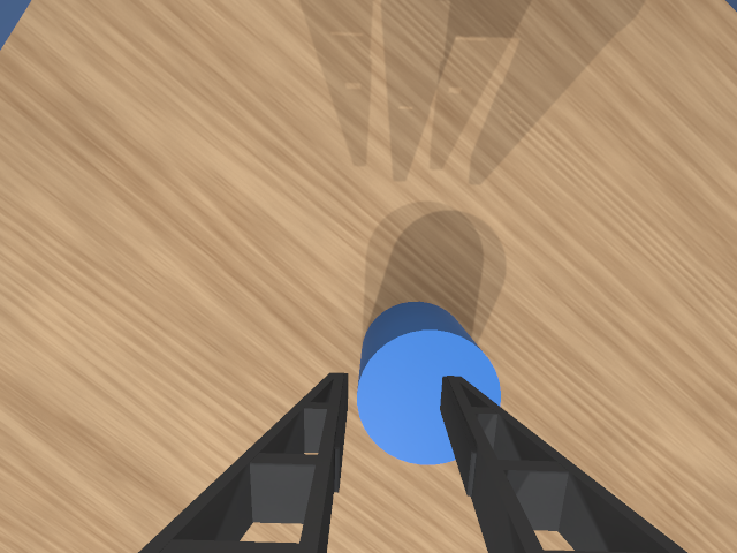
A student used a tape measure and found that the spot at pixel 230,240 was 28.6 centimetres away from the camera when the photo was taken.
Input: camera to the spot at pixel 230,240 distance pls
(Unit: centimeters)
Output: 28.6
